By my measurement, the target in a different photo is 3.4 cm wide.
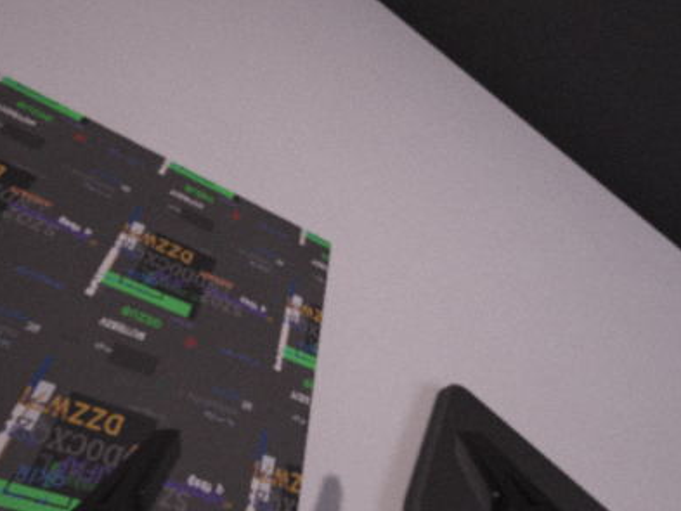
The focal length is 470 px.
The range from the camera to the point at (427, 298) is 26 cm.
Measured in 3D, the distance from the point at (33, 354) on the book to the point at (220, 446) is 6 cm.
